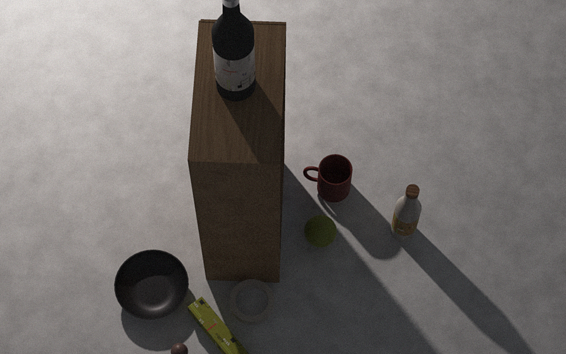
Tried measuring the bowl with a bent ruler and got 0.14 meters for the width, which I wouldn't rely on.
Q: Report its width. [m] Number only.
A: 0.17
